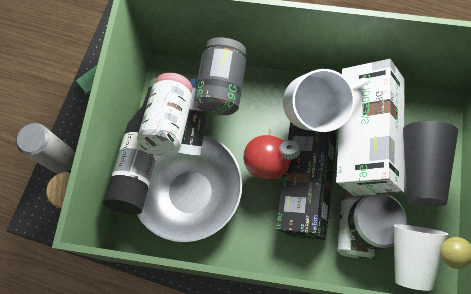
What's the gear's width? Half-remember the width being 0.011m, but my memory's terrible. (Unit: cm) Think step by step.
Depth ≈ 77.6 cm
Edges: (279, 149), (299, 149)
Apparent size = 299 - 279 = 20 px
Focal length ≈ 510 px
Real size = depth · apparent size / focal length = 77.6 · 20 / 510 = 3.0 cm
